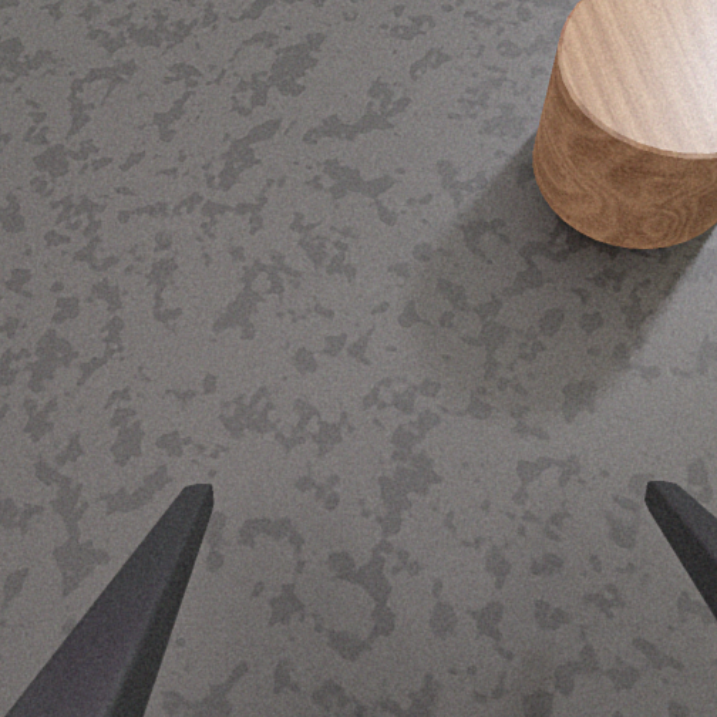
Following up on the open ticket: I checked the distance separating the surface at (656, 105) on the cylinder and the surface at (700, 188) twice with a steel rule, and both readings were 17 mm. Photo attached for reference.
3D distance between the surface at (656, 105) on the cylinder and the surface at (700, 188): 17 mm
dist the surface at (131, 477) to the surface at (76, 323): 37 mm
